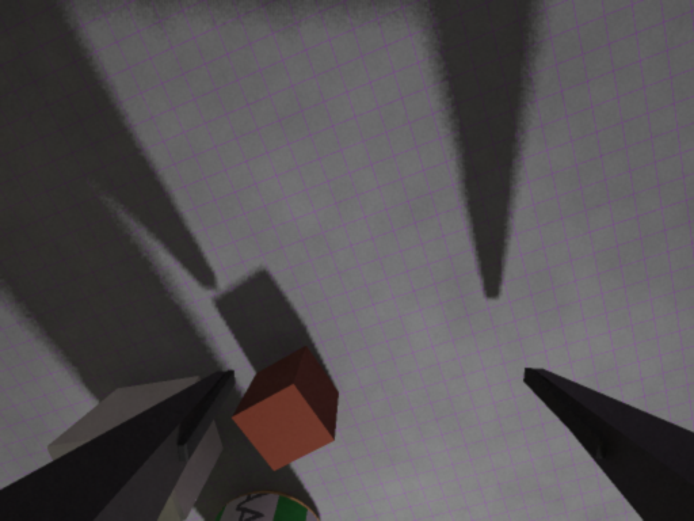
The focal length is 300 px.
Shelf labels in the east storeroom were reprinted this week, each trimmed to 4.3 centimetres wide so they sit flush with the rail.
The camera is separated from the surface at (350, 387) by 12.8 centimetres.
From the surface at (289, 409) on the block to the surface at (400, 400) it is 5.1 centimetres.
